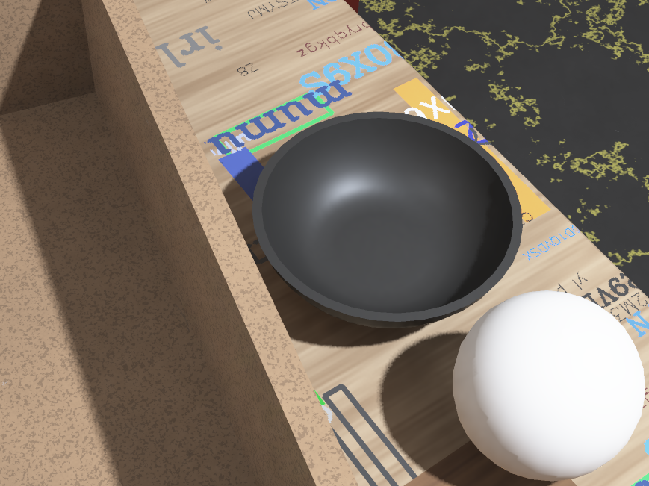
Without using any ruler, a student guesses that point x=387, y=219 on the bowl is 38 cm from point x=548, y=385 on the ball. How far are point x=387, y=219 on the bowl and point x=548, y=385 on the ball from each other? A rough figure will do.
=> About 11 cm, straight-line.
